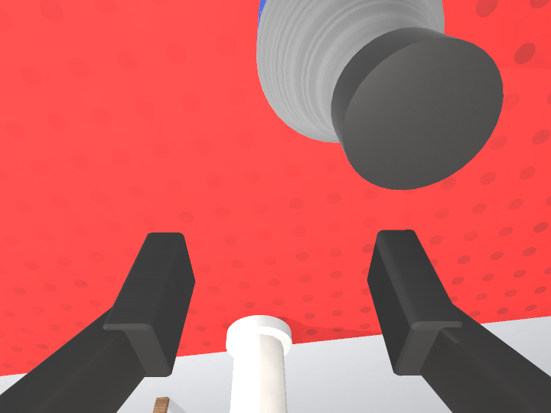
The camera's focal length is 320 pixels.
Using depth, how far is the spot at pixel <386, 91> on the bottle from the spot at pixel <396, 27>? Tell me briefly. About 0.025 metres apart.
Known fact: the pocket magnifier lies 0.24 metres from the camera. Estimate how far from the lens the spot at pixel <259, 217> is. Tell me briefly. 0.332 metres or so.
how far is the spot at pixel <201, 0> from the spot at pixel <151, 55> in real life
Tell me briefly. Approximately 0.054 metres.
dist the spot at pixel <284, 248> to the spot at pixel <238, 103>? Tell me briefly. Roughly 0.166 metres in a straight line.
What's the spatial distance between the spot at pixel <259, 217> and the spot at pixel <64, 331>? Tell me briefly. That's roughly 0.324 metres.
